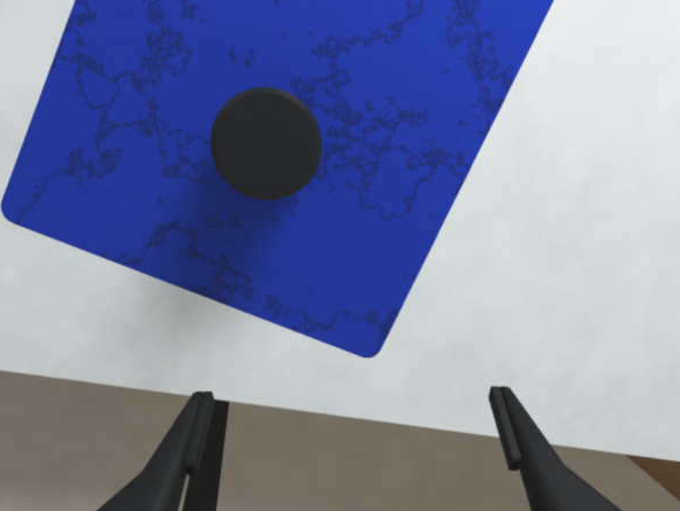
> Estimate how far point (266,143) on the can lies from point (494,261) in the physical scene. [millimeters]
272
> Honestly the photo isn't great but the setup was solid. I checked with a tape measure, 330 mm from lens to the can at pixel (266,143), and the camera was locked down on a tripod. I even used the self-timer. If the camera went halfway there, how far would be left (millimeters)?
165
